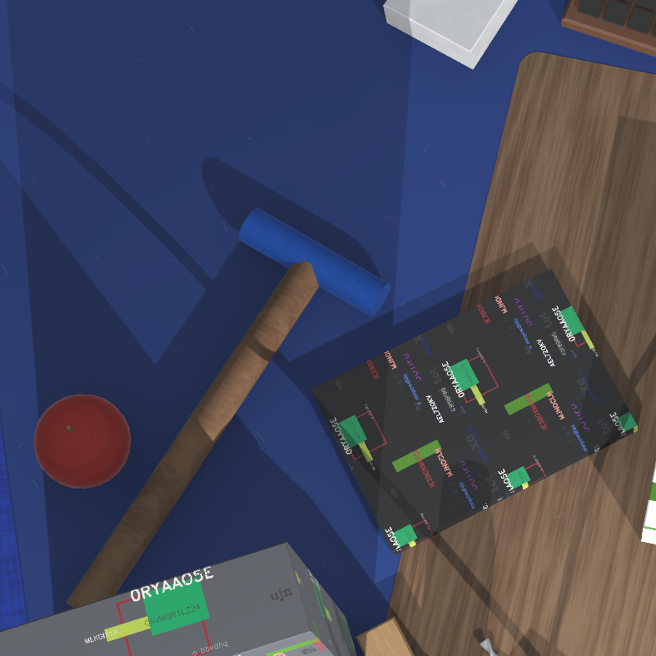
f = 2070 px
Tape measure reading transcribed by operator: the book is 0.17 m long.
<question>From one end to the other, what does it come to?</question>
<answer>0.17 m</answer>
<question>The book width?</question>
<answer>0.12 m</answer>
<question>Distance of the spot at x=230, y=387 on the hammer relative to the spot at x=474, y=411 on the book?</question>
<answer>0.15 m</answer>
